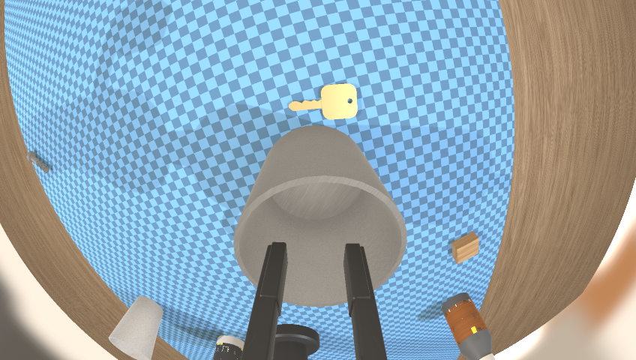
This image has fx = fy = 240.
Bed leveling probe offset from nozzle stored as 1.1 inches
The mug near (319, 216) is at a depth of 8.6 inches.
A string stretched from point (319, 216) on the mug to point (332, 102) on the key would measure 4 inches.
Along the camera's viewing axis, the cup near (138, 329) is 8.9 inches out.
